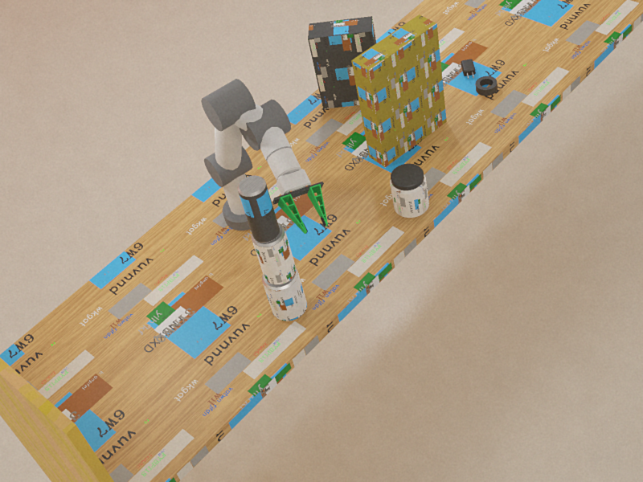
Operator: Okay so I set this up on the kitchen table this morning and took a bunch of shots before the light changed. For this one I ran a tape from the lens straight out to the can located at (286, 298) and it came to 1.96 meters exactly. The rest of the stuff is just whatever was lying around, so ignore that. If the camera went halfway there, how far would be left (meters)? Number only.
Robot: 0.98
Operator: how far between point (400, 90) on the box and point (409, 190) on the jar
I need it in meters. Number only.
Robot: 0.24
